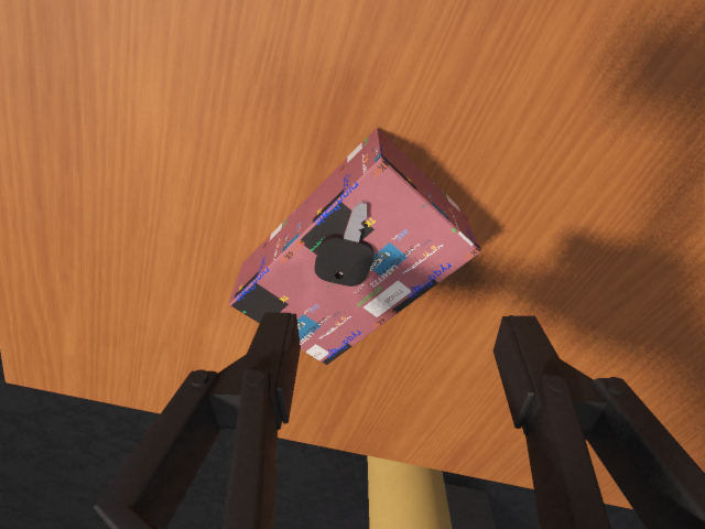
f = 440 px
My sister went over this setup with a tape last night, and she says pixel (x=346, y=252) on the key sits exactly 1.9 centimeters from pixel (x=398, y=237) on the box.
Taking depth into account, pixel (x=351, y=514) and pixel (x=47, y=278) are 148.7 centimeters apart.
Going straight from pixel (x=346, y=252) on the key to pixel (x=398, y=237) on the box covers 1.9 centimeters.
